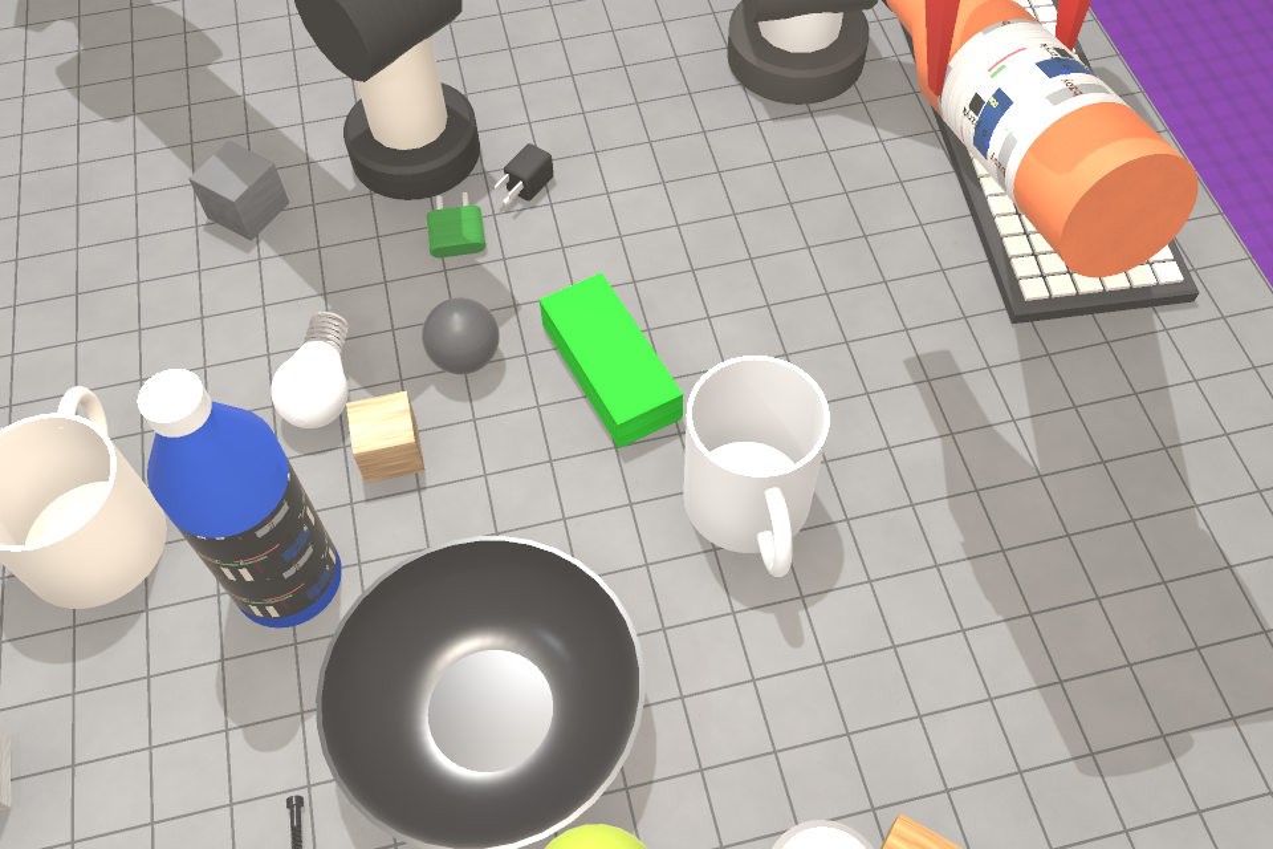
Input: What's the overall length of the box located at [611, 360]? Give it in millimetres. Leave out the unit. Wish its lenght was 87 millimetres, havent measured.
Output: 117
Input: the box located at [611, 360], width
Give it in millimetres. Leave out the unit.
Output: 52
